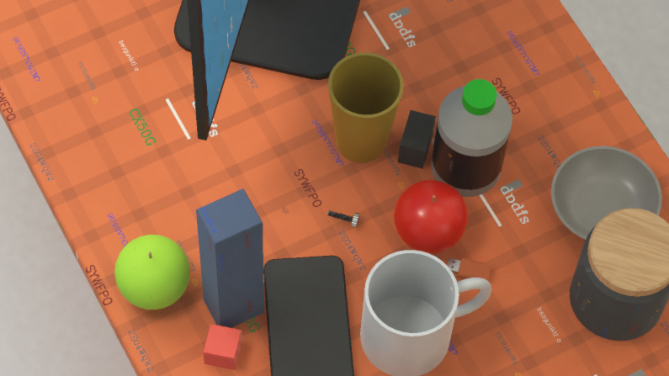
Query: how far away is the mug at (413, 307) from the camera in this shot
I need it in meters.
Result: Approximately 1.76 m
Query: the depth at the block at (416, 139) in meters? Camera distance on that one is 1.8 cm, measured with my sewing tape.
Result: I think there's been a mix-up: it looks like 1.8 m, not 1.8 cm.
